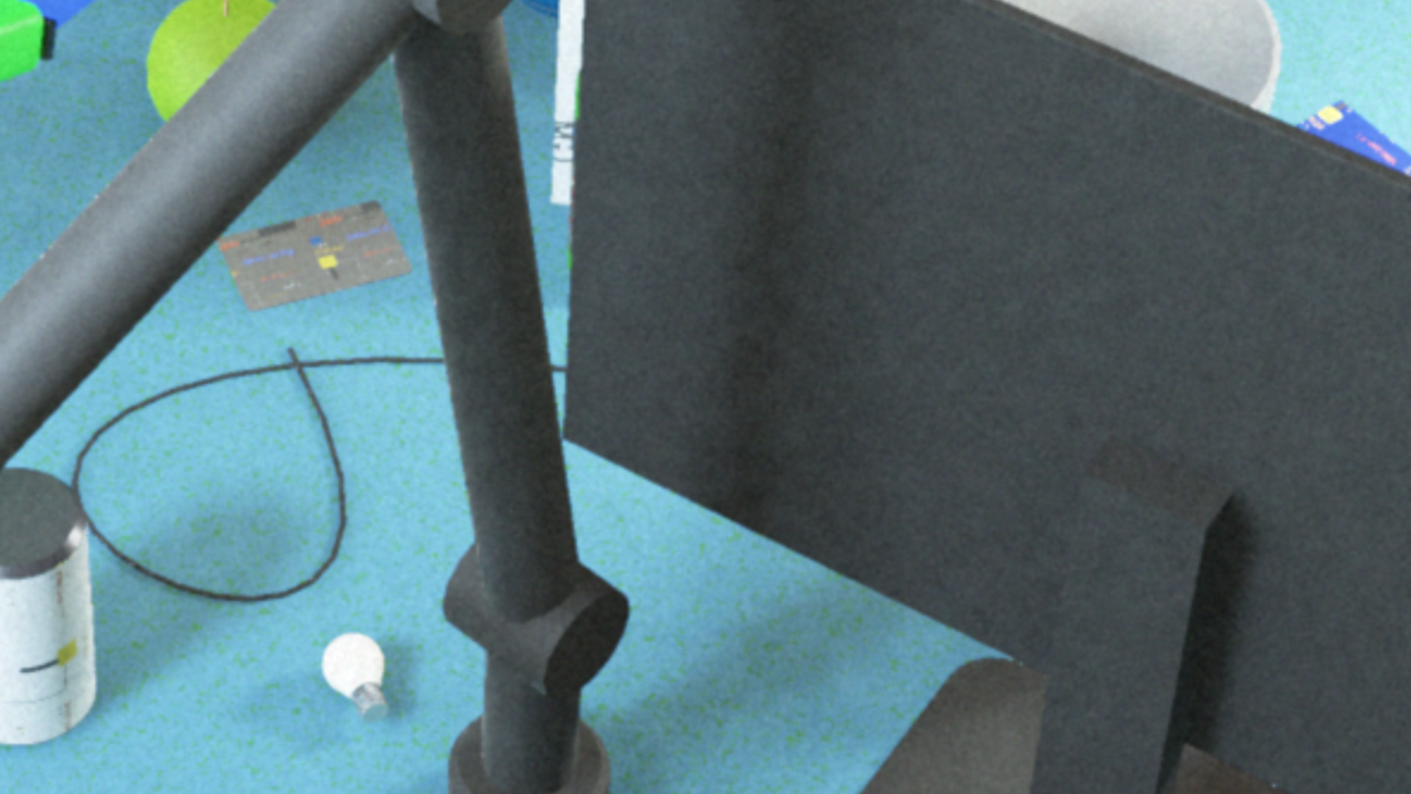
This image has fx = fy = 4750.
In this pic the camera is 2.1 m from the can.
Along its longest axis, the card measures 0.09 m.
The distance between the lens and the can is 2.1 m.
